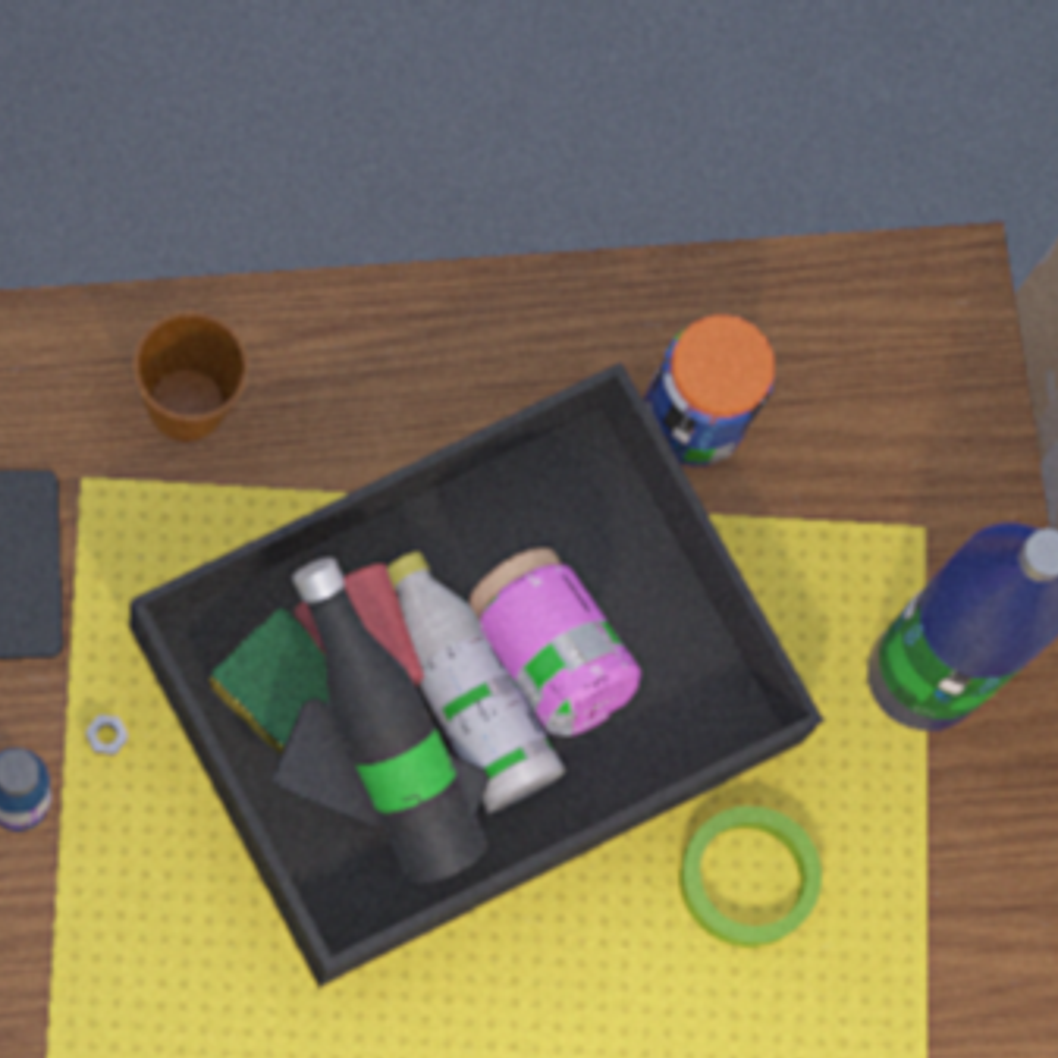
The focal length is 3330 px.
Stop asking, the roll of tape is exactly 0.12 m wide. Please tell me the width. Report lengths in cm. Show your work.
Actual size = 12.0 cm (from the question)
No estimate is needed, so the answer is 12.0 cm.
